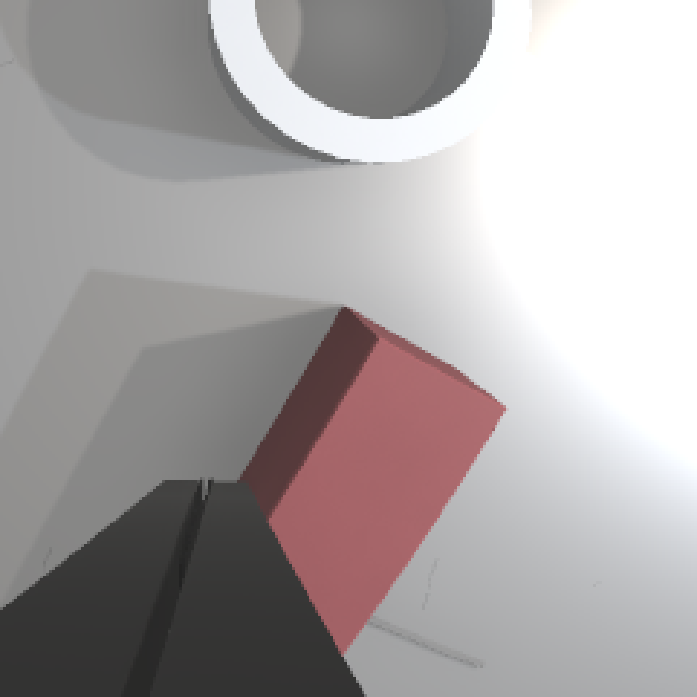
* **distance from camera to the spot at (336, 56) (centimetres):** 27
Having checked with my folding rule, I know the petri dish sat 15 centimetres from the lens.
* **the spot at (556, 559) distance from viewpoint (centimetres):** 33.3
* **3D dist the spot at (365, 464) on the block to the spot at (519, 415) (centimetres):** 9.5
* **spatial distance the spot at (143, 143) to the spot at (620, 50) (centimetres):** 19.1
